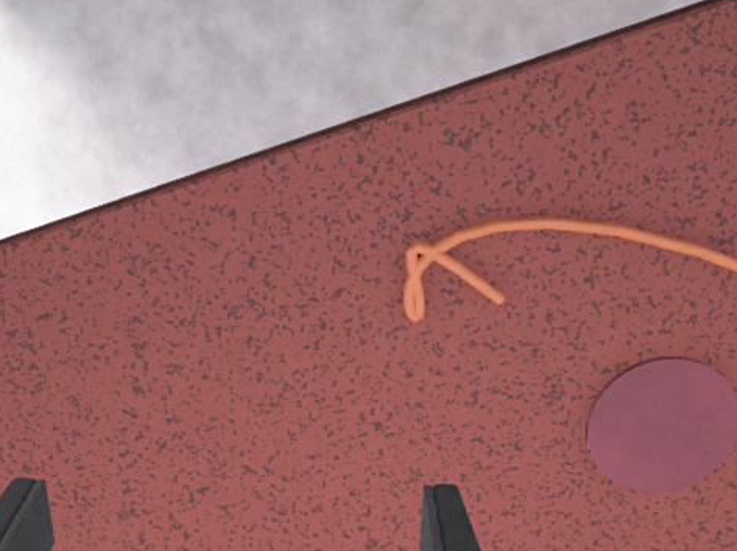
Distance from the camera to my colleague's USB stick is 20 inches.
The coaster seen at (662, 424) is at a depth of 18 inches.
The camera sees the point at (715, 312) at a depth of 18 inches.
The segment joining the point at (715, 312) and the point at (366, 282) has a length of 8 inches.
